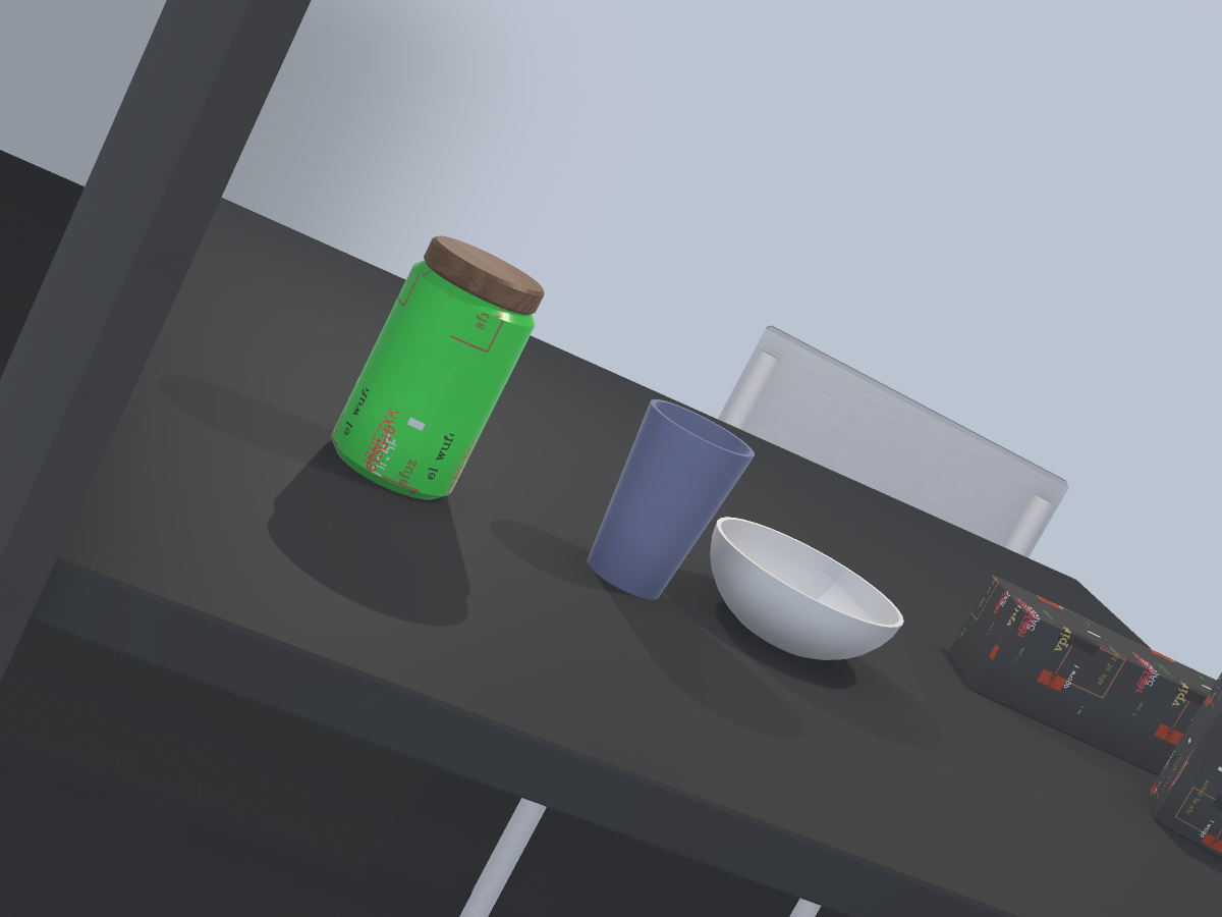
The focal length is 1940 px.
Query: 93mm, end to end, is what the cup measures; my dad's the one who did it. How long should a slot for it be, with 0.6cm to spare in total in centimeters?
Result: 9.9cm
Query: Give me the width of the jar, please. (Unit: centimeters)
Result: 5.9cm
